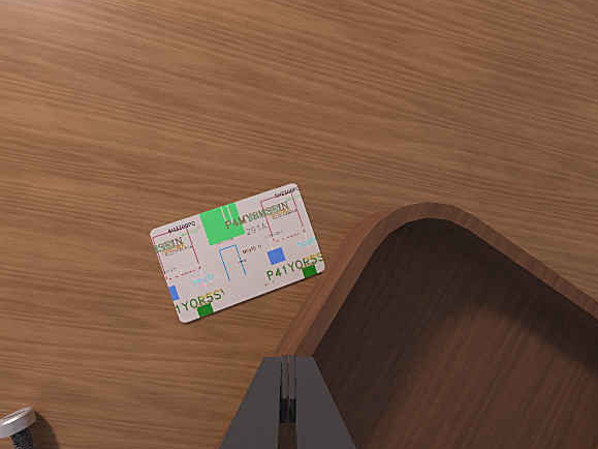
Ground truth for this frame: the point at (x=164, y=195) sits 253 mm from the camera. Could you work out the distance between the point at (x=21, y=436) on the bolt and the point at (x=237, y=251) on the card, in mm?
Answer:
It comes to 167 mm.
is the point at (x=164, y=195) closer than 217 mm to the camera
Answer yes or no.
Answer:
No
